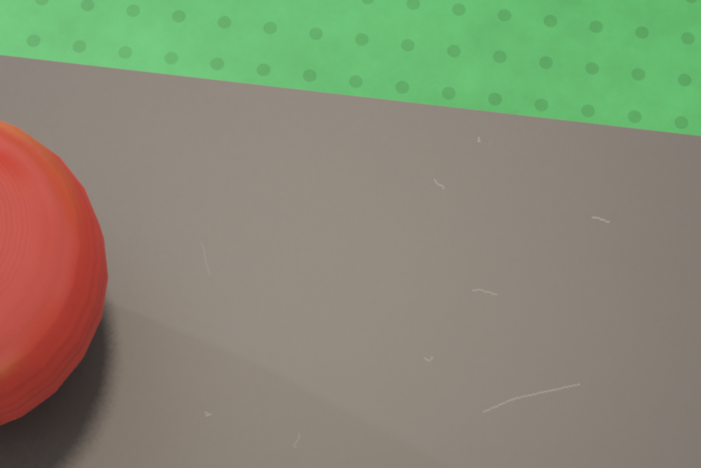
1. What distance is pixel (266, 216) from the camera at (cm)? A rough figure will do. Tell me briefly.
The camera is 51 centimeters from pixel (266, 216).
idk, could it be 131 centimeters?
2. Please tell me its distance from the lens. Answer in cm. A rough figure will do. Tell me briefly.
Depth: 51 centimeters.
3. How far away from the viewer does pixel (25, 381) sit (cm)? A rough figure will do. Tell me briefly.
Somewhere near 44 centimeters.
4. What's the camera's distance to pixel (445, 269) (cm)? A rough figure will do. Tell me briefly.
Close to 50 centimeters.
